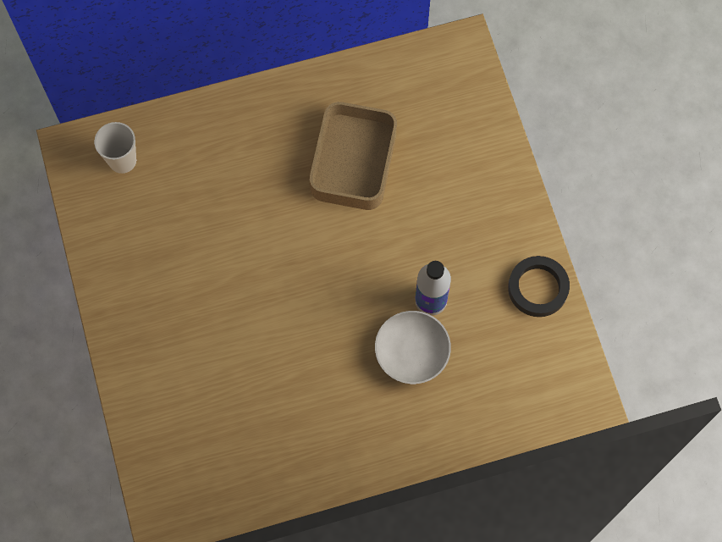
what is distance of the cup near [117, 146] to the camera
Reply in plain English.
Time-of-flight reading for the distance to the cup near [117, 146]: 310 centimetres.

The answer is 310 centimetres.

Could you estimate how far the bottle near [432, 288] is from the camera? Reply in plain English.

It's 285 centimetres away.

